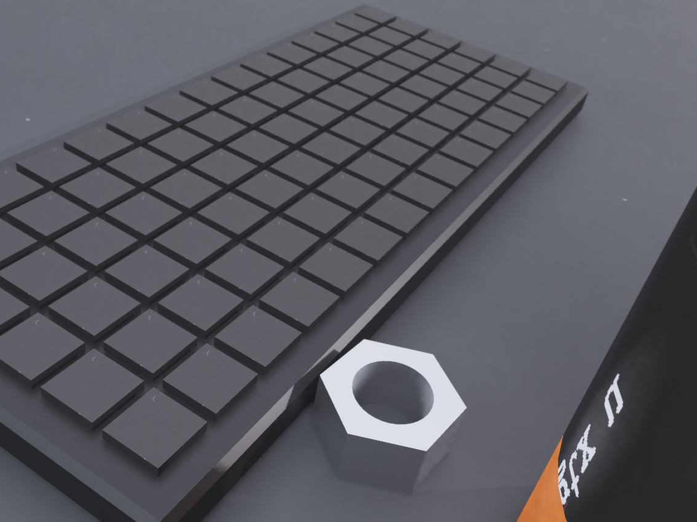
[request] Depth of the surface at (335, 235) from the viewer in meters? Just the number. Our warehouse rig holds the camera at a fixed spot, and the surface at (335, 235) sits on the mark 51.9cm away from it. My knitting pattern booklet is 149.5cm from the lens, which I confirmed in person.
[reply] 0.519
